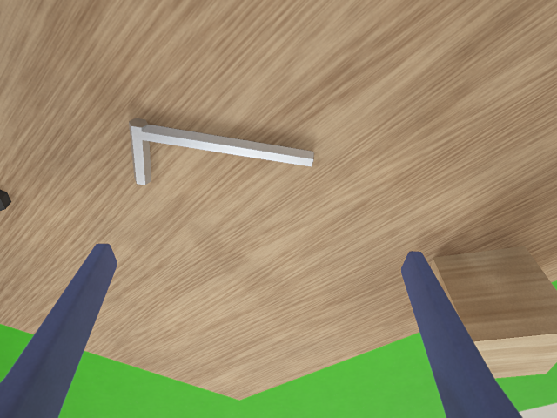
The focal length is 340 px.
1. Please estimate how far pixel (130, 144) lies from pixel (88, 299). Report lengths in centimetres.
roughly 5.8 cm
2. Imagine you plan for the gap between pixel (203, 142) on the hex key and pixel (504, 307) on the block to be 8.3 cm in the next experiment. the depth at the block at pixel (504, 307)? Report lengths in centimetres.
roughly 16.1 cm
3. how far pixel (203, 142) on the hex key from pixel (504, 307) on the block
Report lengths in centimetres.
roughly 15.6 cm
